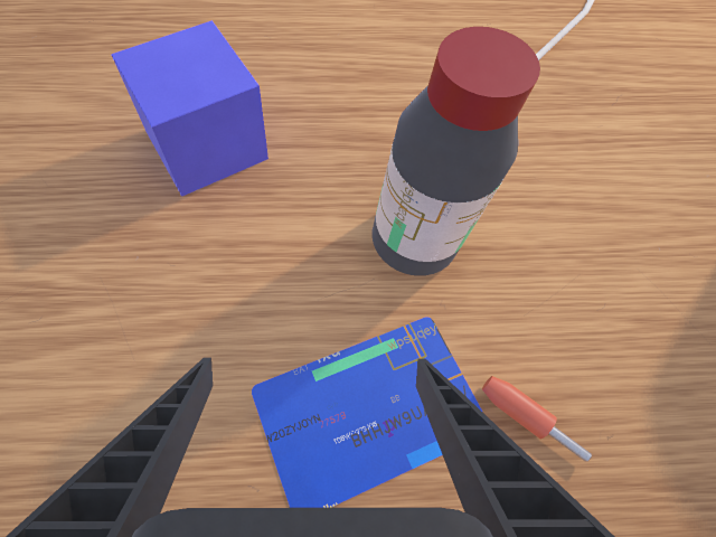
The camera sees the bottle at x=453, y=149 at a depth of 14.6 cm.
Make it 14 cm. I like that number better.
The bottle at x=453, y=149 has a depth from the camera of 14.6 cm.
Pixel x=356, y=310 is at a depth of 20.7 cm.
